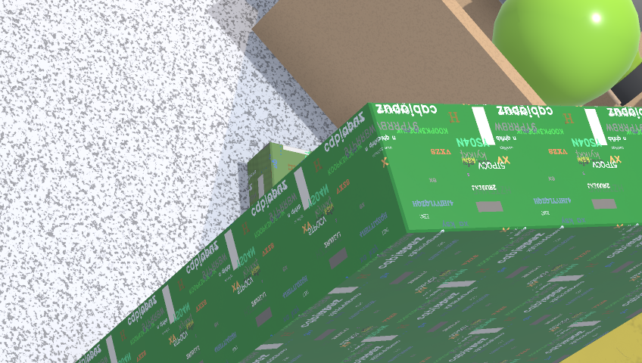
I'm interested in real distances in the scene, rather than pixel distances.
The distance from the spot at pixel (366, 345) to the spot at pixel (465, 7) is 40.1 centimetres.
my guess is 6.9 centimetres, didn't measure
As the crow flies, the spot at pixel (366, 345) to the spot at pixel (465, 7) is 40.1 centimetres.
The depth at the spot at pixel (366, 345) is 78.7 centimetres.
